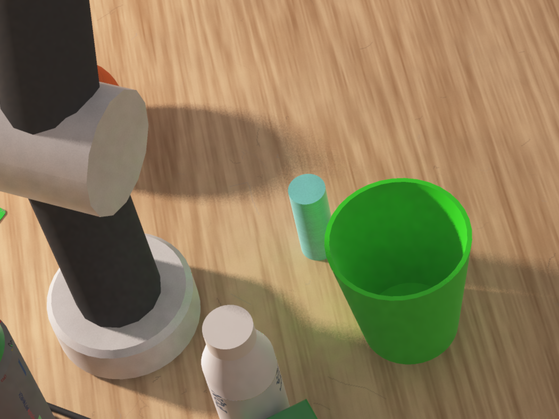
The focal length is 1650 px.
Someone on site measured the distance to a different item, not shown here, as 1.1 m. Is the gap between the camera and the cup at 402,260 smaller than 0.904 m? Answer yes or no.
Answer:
No.
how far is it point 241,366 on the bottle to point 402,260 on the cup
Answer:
It's about 0.163 m.
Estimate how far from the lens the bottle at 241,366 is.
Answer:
Somewhere near 0.959 m.
